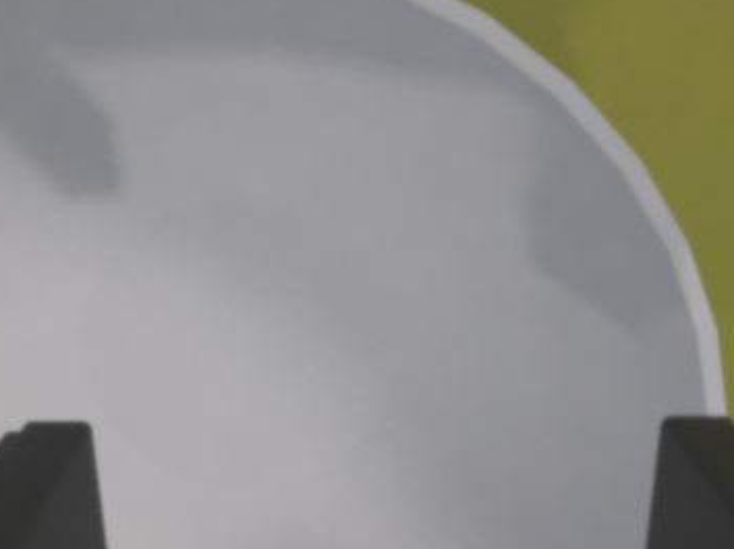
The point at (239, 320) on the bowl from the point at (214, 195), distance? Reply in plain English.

Taking depth into account, the point at (239, 320) on the bowl and the point at (214, 195) are 0.03 m apart.

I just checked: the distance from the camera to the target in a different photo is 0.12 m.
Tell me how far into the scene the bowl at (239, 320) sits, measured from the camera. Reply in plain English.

The depth of the bowl at (239, 320) is 0.18 m.

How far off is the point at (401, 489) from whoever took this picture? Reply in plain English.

The distance from the camera to the point at (401, 489) is 0.19 m.

